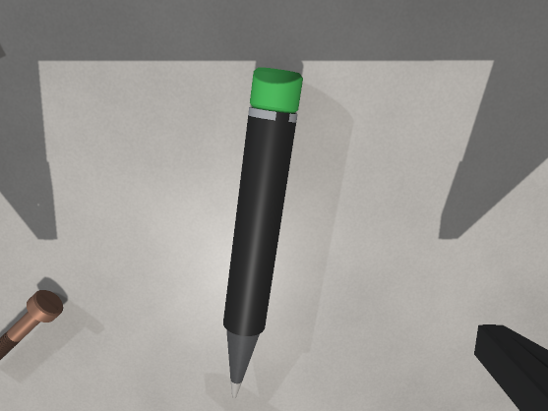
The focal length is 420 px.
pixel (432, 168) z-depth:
11.9 cm
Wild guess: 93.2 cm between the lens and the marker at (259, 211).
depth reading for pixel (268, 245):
11.2 cm
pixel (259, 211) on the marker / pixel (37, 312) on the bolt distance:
7.1 cm
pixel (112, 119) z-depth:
11.5 cm
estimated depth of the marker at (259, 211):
10.9 cm
